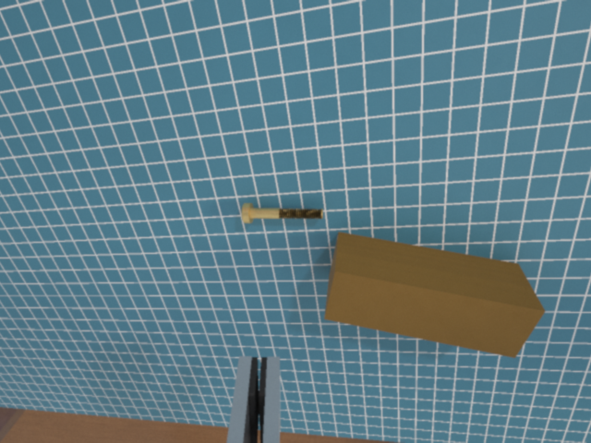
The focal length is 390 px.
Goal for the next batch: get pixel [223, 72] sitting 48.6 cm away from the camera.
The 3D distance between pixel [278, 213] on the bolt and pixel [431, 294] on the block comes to 8.6 cm.
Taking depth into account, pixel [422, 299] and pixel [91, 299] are 23.2 cm apart.
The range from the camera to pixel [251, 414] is 10.7 cm.
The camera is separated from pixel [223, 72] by 18.1 cm.
